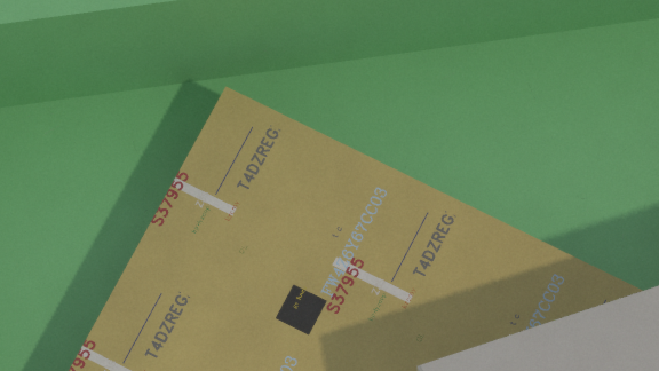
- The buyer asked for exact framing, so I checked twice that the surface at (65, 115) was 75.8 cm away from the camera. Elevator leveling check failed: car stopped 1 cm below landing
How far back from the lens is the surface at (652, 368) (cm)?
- 66.2 cm.
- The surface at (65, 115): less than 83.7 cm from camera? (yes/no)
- Yes.
